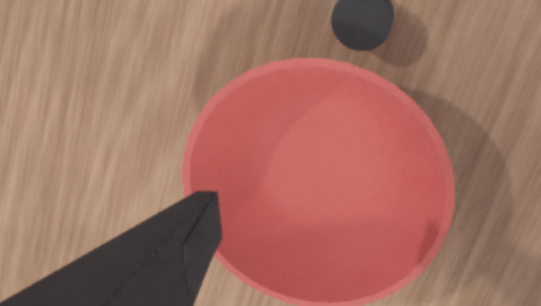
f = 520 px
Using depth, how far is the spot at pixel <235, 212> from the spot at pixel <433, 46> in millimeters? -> 106 mm
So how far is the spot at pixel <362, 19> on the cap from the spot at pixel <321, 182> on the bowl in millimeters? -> 75 mm
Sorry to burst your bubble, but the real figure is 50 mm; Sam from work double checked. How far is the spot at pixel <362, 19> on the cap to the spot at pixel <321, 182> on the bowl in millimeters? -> 50 mm
